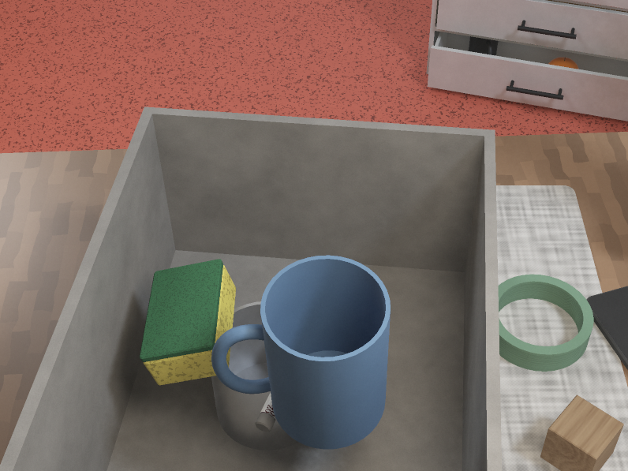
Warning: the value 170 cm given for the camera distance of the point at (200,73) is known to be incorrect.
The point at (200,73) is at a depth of 241 cm.
